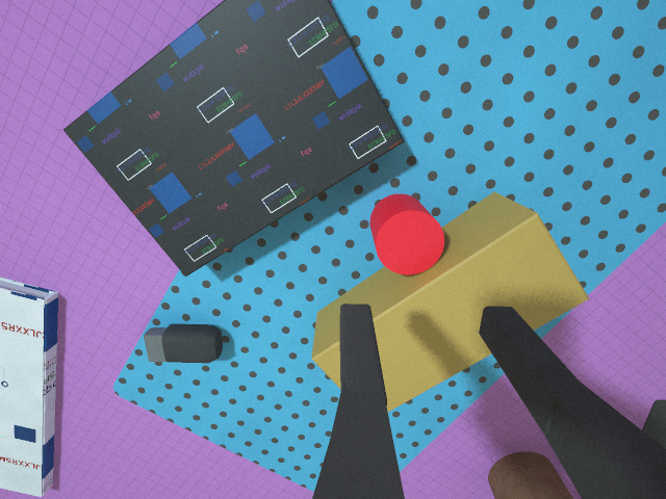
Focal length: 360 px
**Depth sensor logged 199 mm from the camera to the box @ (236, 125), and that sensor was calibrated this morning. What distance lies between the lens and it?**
199 mm

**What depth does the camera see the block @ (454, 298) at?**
about 201 mm

